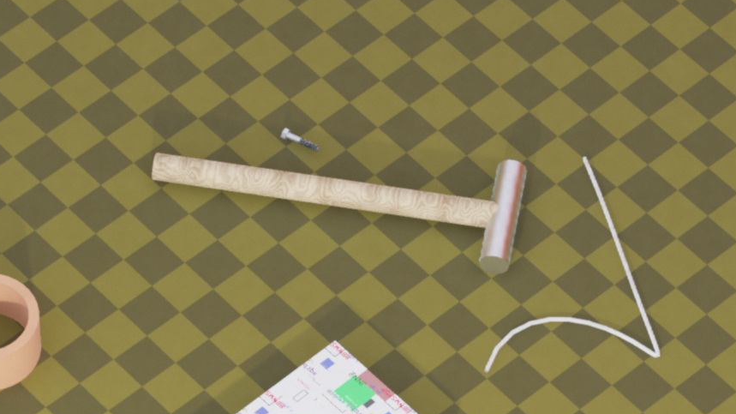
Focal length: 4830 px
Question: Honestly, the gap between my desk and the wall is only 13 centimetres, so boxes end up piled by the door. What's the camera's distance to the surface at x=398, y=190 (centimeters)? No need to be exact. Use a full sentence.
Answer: The surface at x=398, y=190 sits 436 centimetres from the camera.

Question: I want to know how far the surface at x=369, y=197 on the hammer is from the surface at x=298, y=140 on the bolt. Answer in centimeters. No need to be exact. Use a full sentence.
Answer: The vector from the surface at x=369, y=197 on the hammer to the surface at x=298, y=140 on the bolt has a length of 10 centimetres.

